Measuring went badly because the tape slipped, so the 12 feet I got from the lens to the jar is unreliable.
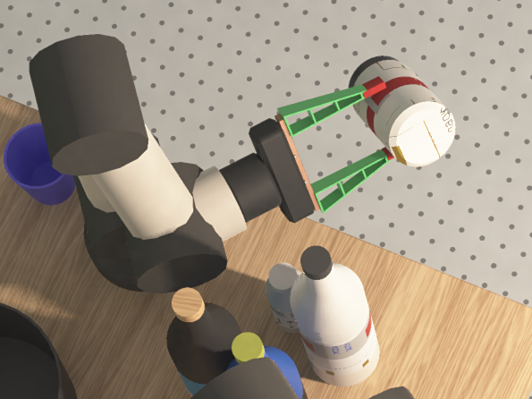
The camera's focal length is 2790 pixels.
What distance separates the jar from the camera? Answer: The depth is 9.4 feet.
